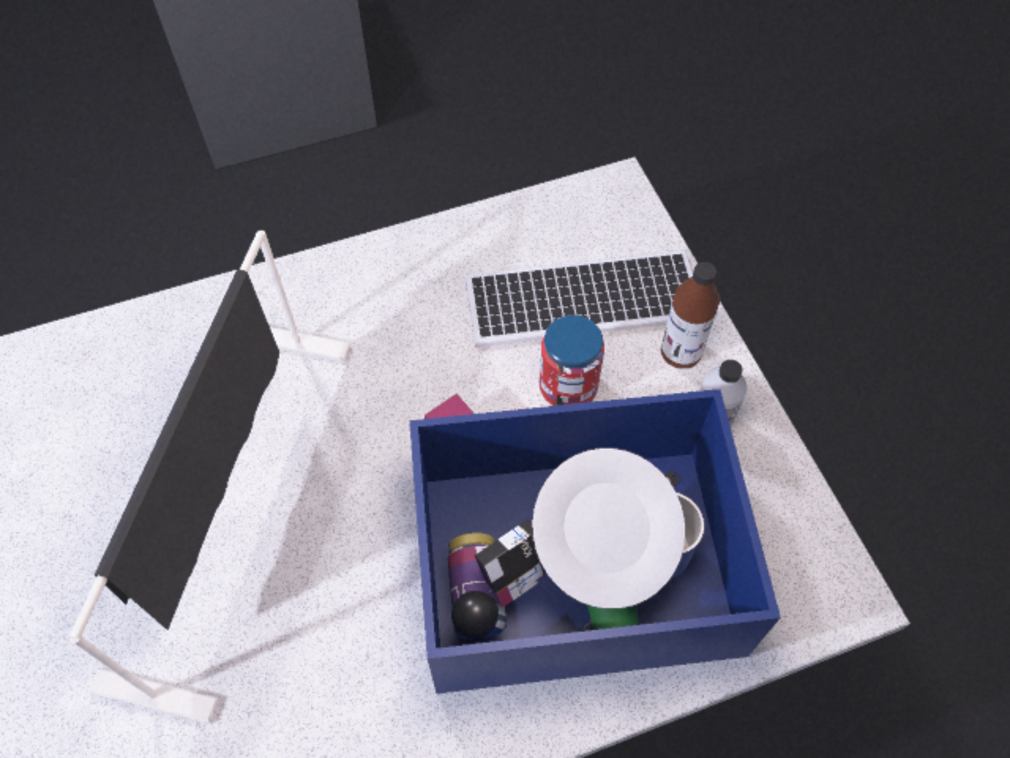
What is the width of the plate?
About 191 mm across.

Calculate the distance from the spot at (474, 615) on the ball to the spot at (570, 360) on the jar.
The distance is about 370 mm.

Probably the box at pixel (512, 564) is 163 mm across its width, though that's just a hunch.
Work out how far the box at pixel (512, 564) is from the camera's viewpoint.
That's 1173 mm.

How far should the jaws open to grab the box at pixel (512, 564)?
About 74 mm across.

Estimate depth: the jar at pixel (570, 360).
The depth is 1310 mm.

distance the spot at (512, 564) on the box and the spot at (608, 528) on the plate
Just about 128 mm.

